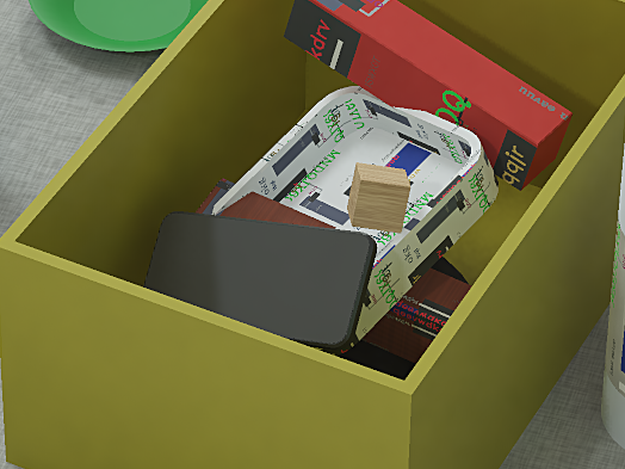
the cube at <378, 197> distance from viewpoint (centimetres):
217
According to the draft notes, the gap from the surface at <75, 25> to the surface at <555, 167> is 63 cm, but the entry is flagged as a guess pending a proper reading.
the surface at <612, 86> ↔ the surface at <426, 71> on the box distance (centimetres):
15
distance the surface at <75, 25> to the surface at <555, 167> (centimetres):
35
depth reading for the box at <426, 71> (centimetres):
224
